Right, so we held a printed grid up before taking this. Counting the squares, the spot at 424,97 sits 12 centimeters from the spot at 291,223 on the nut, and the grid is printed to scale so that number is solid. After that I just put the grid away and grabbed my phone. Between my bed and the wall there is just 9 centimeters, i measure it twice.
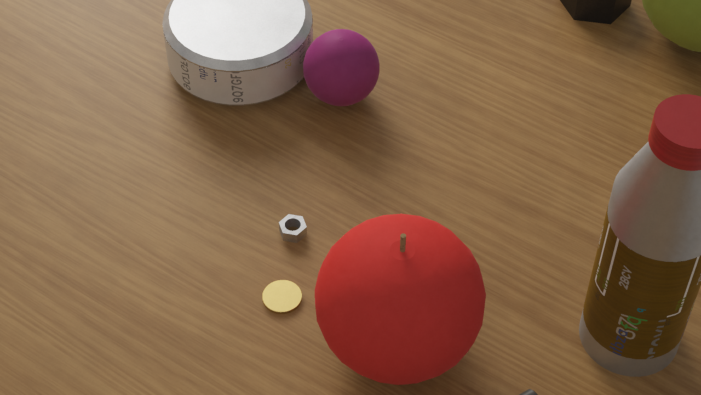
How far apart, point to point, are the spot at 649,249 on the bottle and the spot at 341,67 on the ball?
I get 22.3 centimeters.
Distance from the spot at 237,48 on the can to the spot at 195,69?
2.6 centimeters
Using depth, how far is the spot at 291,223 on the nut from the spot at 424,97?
Straight line: 12 centimeters.
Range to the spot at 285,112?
The depth is 71.8 centimeters.
